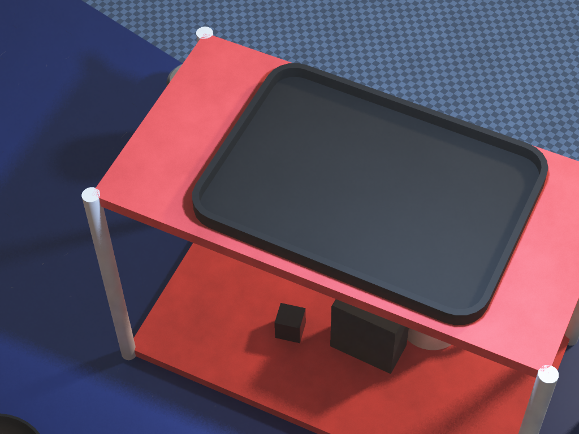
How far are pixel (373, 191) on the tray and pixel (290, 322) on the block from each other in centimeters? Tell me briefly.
About 27.4 cm, straight-line.
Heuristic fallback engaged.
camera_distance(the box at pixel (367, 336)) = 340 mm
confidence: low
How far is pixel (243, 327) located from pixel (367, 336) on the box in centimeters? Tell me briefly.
Estimated: 15.6 cm.
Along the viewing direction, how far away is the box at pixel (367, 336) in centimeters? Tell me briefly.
133.6 cm or so.
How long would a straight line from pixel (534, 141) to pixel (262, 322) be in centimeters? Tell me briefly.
About 145.1 cm, straight-line.
